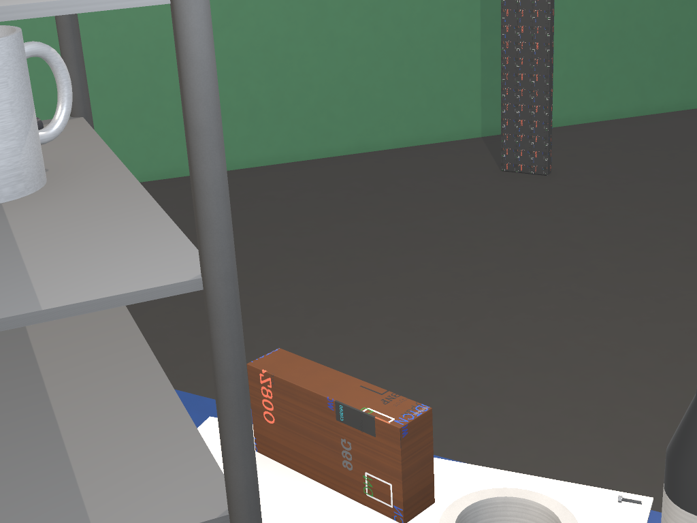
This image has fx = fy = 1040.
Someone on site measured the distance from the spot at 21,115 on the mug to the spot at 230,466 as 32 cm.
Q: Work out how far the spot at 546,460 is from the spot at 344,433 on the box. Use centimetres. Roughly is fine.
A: 160
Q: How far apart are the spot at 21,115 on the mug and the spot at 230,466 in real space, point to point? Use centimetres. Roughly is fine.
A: 32
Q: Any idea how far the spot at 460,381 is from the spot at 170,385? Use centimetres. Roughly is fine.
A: 206
